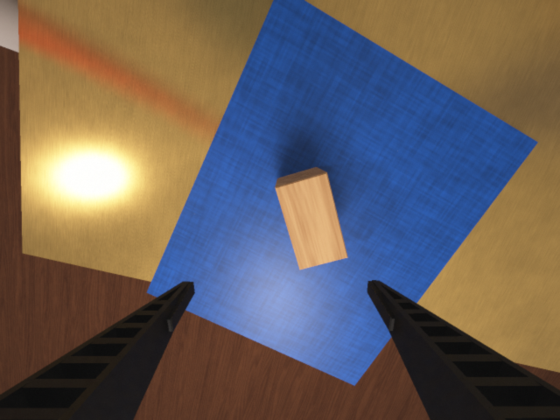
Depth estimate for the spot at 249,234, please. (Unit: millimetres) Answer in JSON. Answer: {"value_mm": 360}
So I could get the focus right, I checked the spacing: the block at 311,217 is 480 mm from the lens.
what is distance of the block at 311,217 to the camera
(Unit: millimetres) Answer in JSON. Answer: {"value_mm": 480}
